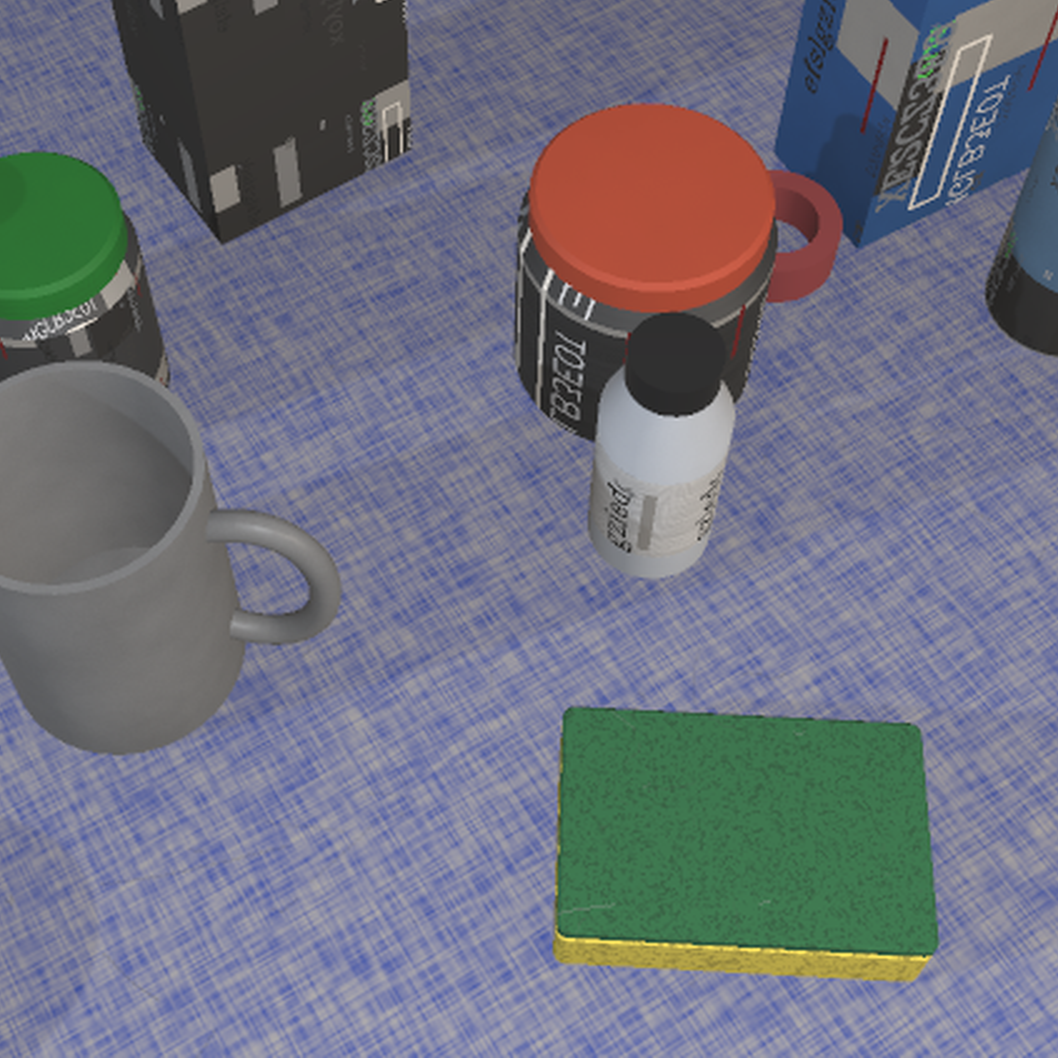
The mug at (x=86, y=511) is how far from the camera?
Depth: 599 mm.
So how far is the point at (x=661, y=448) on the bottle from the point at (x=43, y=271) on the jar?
That's roughly 201 mm.
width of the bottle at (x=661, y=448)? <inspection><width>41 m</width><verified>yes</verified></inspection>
Roughly 41 mm. The 41 m figure must have the wrong number or unit.
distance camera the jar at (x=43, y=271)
570 mm, roughly.
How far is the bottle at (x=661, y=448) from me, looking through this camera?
Its depth is about 558 mm.
